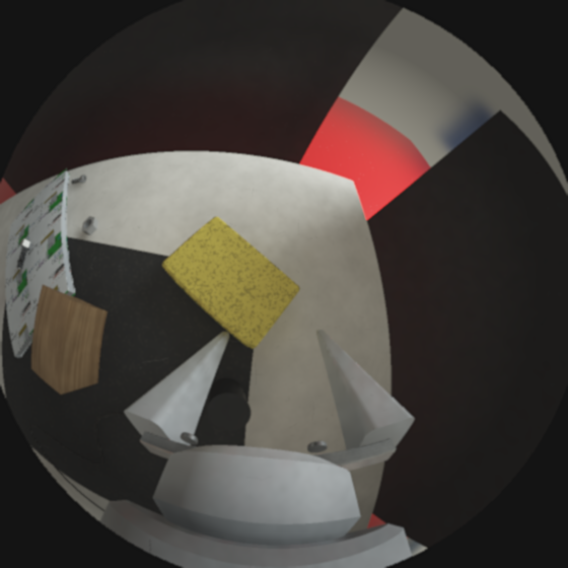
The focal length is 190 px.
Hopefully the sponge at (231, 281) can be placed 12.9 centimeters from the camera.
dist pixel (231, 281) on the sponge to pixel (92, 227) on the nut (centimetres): 18.6
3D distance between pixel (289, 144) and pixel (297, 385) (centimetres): 60
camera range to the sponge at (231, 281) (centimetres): 13.1
